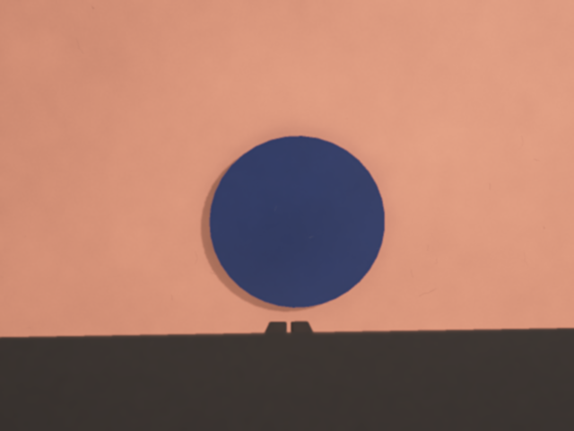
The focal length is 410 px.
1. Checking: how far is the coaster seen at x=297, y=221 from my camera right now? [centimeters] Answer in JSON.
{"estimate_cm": 20.6}
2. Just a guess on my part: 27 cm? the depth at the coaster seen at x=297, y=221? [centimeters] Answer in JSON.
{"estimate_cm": 20.6}
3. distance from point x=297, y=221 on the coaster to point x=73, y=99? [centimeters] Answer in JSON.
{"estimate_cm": 12.3}
